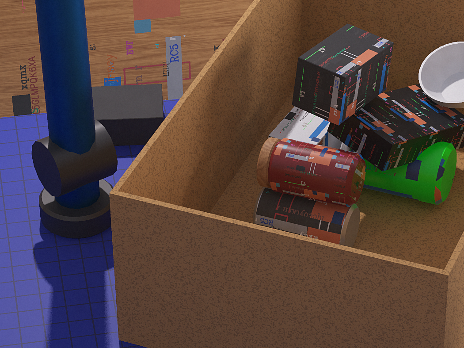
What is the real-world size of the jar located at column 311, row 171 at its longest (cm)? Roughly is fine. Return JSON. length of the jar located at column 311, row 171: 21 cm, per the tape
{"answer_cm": 21}

